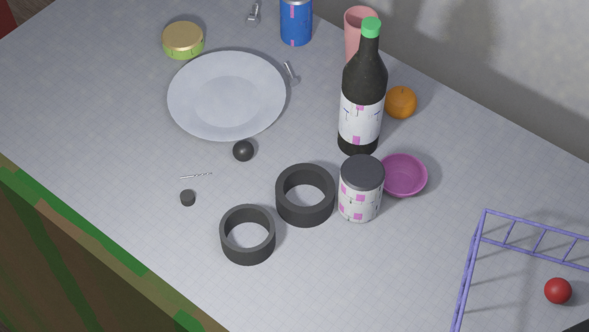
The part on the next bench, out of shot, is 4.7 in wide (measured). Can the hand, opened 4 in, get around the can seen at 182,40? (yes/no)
Yes
